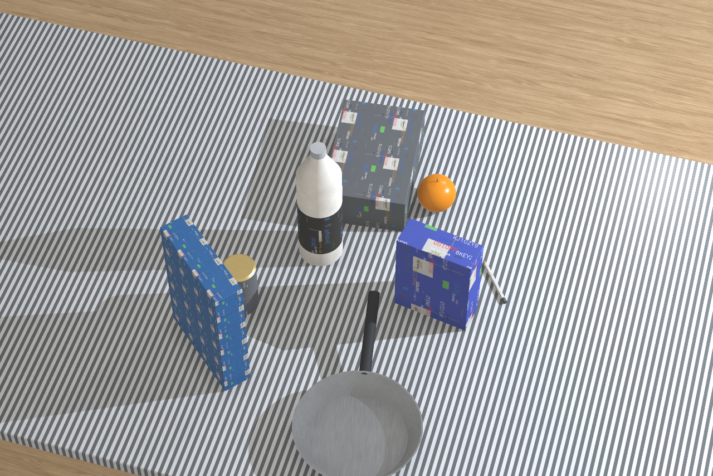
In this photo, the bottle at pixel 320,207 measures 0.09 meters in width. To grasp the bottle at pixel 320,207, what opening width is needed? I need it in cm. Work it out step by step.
Physical size ≈ 9.0 cm (given)
Answer: 9.0 cm
